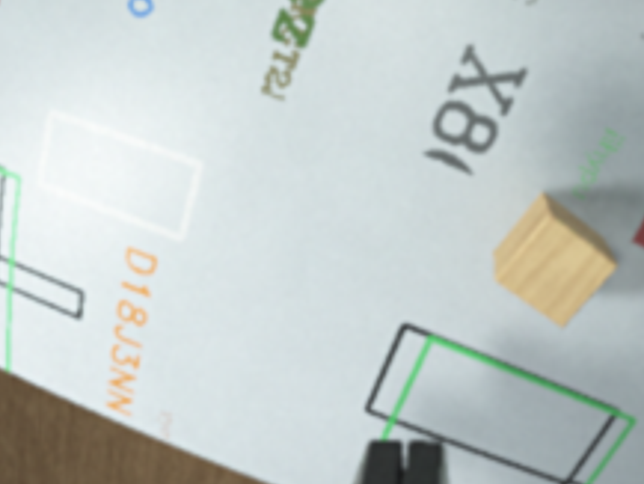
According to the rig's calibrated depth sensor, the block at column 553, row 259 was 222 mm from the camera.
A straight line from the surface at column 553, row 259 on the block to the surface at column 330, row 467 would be 169 mm long.
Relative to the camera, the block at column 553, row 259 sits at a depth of 222 mm.
